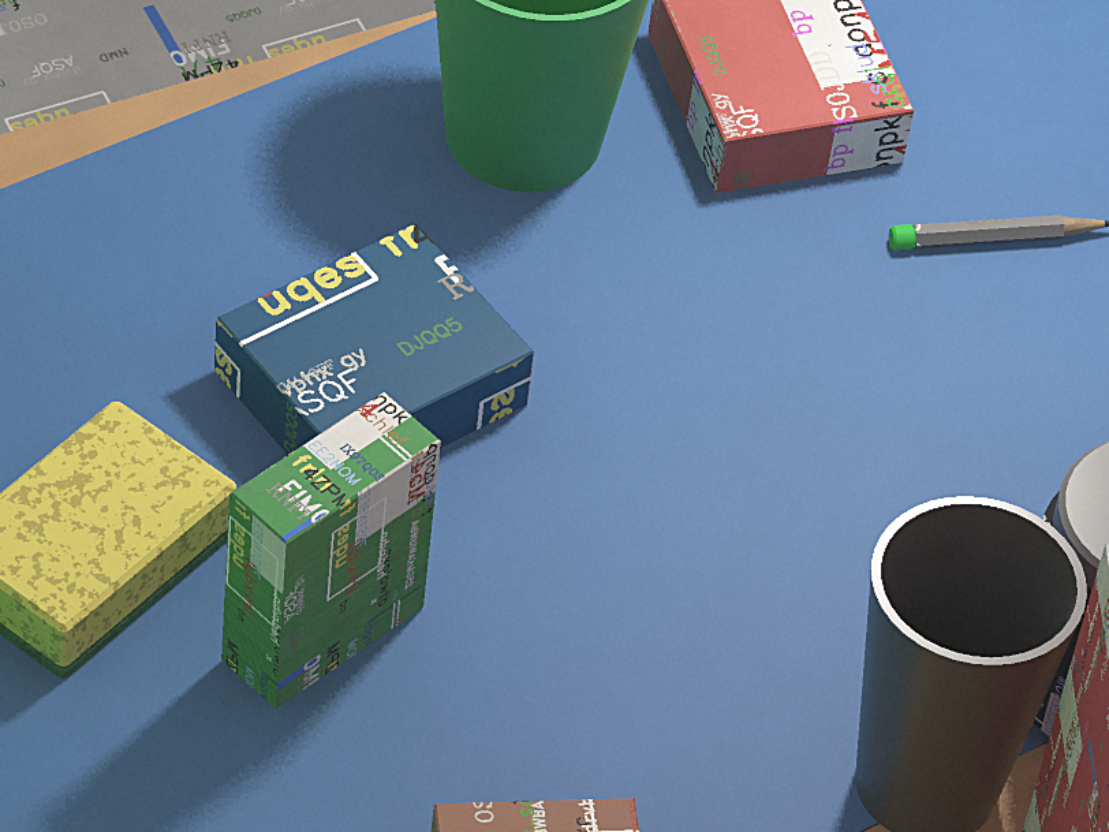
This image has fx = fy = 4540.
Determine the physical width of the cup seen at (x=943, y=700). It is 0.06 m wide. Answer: 0.06 m
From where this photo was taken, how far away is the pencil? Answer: About 1.66 m
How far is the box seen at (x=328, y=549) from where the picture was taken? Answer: About 1.48 m
